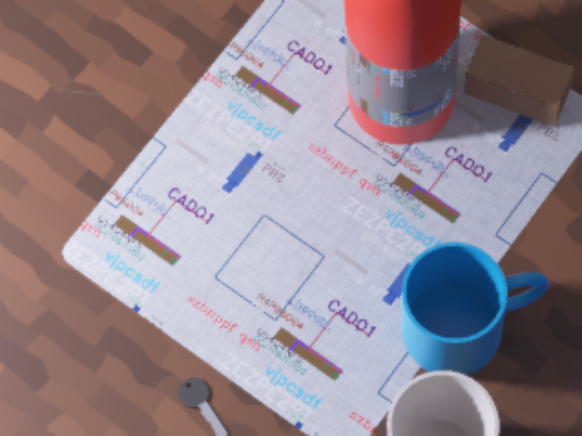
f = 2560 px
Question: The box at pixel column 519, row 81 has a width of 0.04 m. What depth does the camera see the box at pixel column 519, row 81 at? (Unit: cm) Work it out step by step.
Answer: Physical size = 4.0 cm (your figure)
Edge pixels: (508, 107), (529, 51)
Apparent size = √((529 - 508)² + (107 - 51)²) = 60 px
Depth = focal length × physical size / apparent size = 2560 × 4.0 / 60 = 170.7 cm
